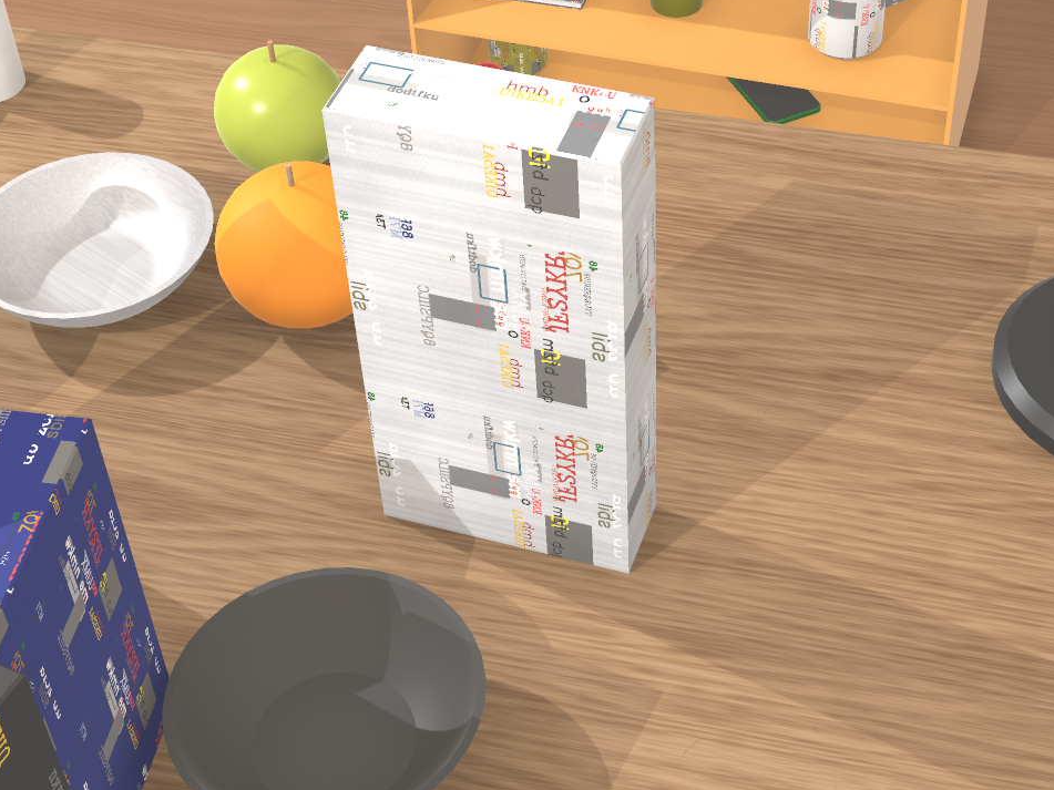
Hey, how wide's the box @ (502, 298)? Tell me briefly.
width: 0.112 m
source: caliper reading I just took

From what you told me, 0.112 m.

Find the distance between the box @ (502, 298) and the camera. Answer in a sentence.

The depth is 0.696 m.

